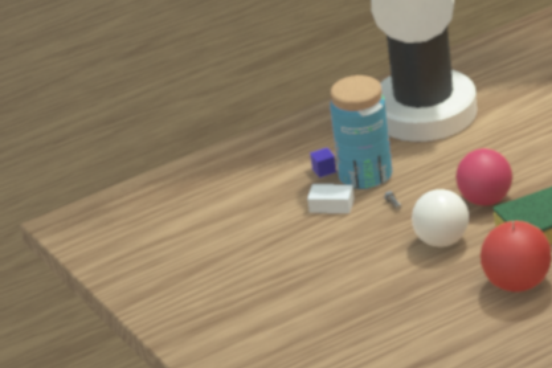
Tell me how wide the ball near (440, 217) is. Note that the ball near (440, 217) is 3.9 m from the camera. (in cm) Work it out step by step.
Depth = 390.0 cm (as stated)
Edge pixels: (412, 217), (467, 217)
Size in the image = 467 - 412 = 55 px
Focal length ~ 2740 px
True size = depth * size in the image / focal length = 390.0 * 55 / 2740 = 7.8 cm
